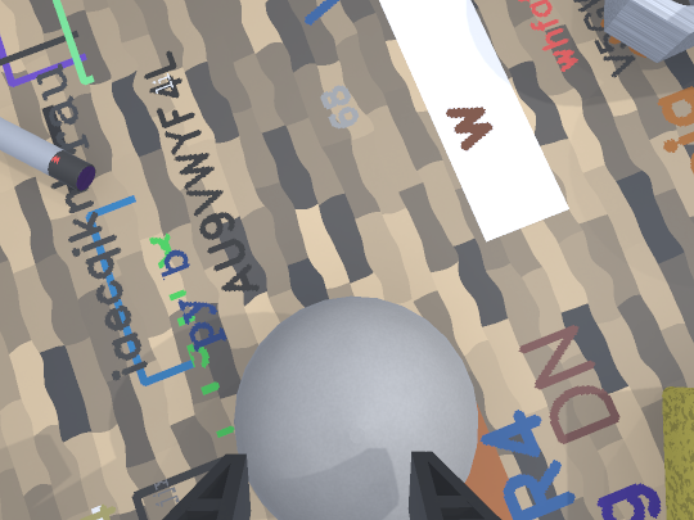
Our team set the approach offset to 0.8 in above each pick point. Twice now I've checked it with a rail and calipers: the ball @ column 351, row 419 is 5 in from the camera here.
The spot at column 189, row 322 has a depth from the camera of 7.7 in.
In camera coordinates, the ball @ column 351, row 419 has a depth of 5 in.
